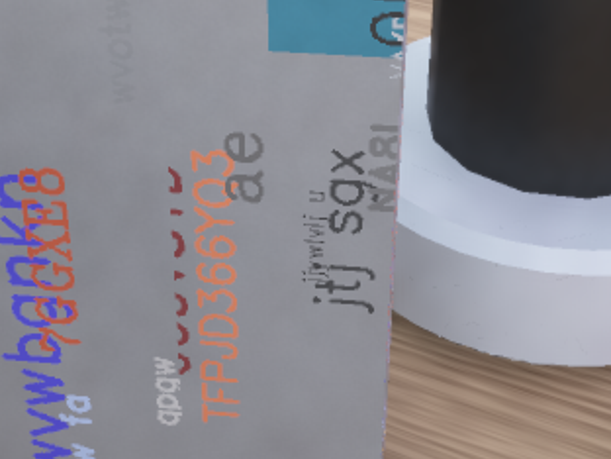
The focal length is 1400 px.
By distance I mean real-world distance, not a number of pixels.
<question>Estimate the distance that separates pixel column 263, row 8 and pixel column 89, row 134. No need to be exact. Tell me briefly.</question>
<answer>Estimated: 0.04 m.</answer>
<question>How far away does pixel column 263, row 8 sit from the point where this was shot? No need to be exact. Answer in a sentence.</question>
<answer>The depth is 0.22 m.</answer>
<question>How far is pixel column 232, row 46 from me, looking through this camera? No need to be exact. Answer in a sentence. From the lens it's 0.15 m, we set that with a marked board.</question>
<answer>The depth is 0.15 m.</answer>
